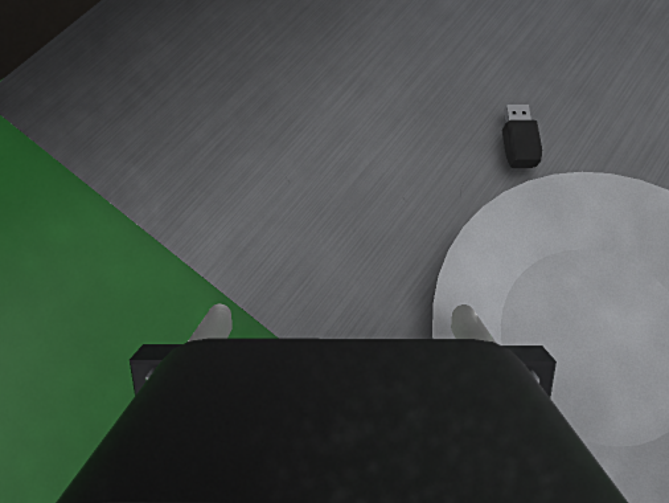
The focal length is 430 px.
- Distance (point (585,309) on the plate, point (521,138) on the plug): 0.09 m
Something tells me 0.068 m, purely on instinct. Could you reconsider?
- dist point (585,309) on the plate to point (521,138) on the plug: 0.09 m
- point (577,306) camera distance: 0.201 m
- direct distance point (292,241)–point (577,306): 0.138 m
